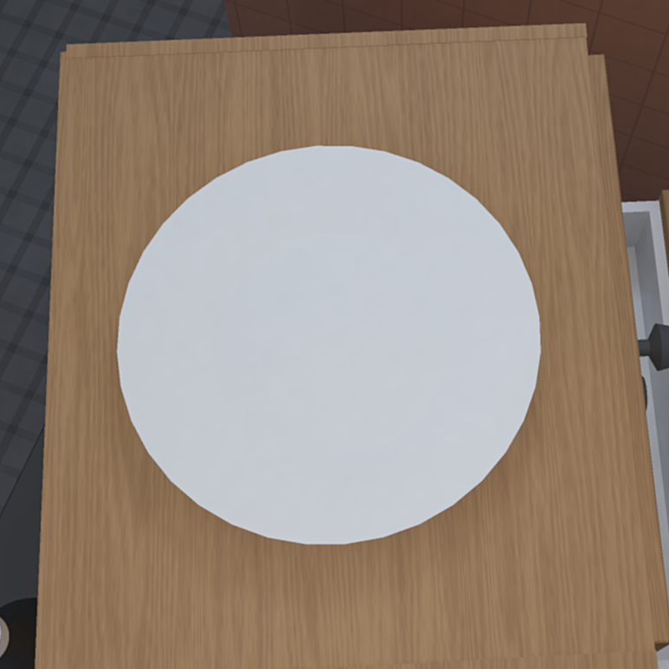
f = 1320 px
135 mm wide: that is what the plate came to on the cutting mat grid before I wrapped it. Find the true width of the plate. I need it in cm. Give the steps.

Physical size = 13.5 cm (your figure)
So the width is 13.5 cm.
